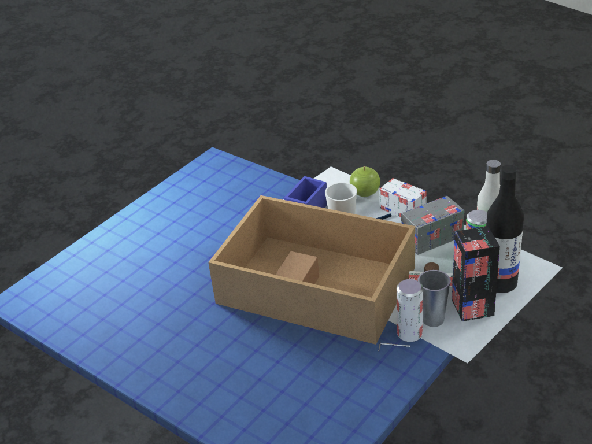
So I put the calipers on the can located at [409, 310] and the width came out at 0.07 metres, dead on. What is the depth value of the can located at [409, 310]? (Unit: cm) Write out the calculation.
Physical size ≈ 7.0 cm (as stated)
Opposite edges: (396, 310), (422, 310)
Size in the image = 422 - 396 = 26 px
Focal length ≈ 890 px
Distance = focal length × physical size / size in the image = 890 × 7.0 / 26 = 239.6 cm
